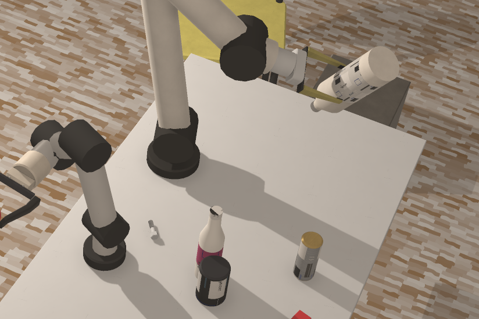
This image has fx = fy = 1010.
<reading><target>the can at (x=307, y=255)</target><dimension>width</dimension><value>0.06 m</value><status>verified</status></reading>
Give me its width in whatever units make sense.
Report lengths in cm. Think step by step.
Real size ~ 6.0 cm, as given
So the width is 6.0 cm.
